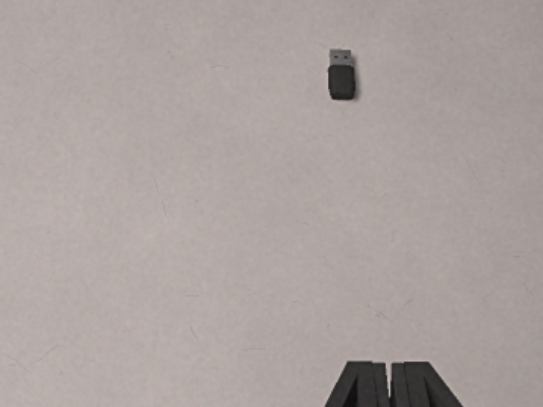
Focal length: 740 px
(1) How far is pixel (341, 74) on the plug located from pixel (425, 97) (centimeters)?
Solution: 4.9 cm
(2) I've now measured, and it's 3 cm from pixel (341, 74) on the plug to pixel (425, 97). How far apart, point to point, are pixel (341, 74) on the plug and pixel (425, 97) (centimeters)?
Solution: 3 cm
